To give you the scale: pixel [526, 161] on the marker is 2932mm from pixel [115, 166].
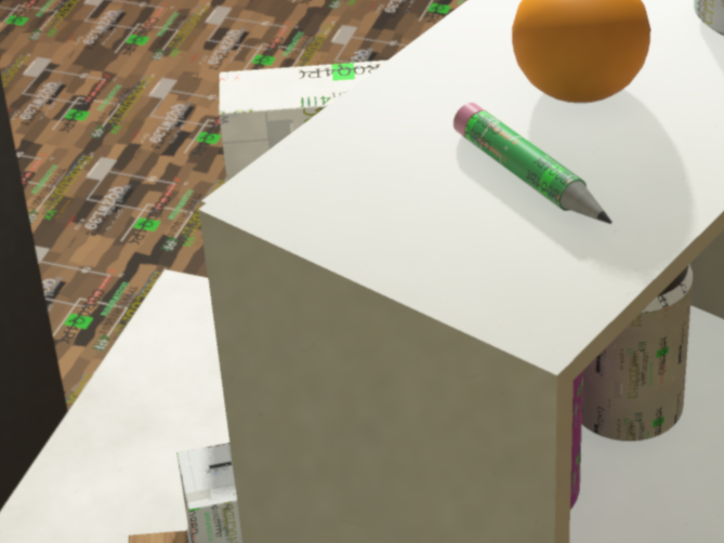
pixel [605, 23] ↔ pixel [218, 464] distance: 851mm
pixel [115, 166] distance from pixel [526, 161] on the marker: 2932mm
